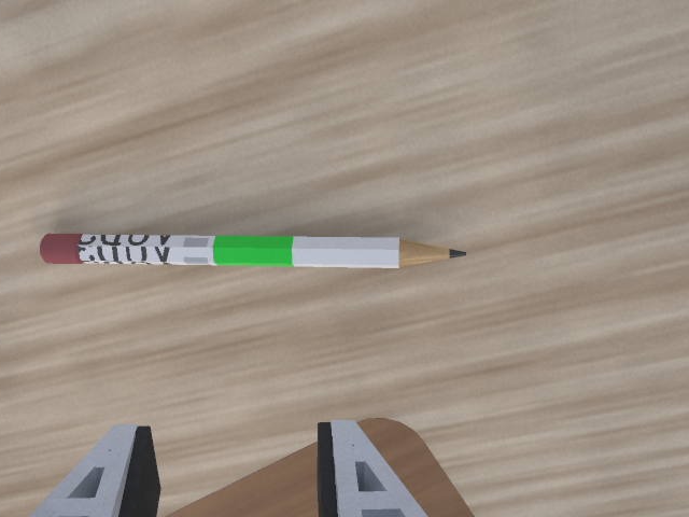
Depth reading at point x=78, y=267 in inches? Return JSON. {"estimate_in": 8.4}
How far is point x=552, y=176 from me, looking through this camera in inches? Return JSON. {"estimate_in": 7.6}
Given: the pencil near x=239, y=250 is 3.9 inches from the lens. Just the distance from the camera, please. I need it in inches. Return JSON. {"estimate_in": 3.9}
